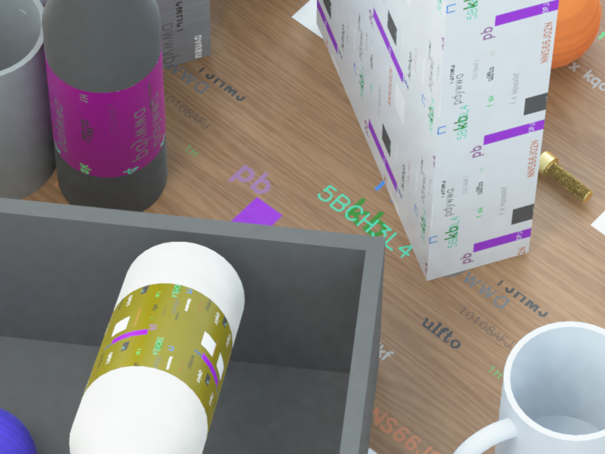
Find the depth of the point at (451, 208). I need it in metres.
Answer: approximately 1.62 metres
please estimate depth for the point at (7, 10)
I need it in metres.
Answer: approximately 1.66 metres
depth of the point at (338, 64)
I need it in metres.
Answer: approximately 1.74 metres
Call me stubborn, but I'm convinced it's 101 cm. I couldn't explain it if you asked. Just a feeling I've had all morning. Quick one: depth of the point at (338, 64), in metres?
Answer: approximately 1.74 metres
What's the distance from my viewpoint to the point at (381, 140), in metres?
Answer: approximately 1.69 metres
